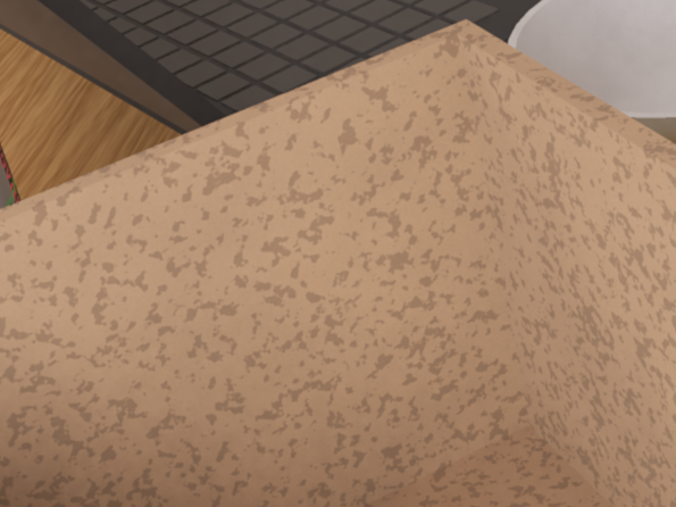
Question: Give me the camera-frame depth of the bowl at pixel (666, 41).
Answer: 23.1 inches.

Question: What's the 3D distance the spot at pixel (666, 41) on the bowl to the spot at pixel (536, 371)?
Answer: 8.8 inches.

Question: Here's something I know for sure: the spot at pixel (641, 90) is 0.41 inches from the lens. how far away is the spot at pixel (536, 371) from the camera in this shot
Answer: 15.9 inches.

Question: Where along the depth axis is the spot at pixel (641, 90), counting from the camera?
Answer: 0.41 inches can't be right. It looks like about 22.2 inches.

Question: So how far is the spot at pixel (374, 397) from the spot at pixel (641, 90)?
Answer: 8.5 inches.

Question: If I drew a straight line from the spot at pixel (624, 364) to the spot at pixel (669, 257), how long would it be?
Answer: 1.8 inches.

